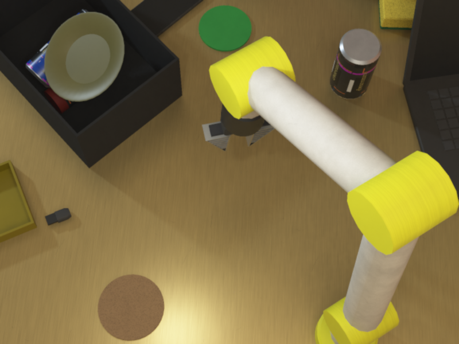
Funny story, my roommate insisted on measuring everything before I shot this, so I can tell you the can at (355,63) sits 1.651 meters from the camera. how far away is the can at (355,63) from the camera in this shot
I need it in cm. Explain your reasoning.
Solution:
Distance = 165.1 cm (your figure)
So the depth is 165.1 cm.
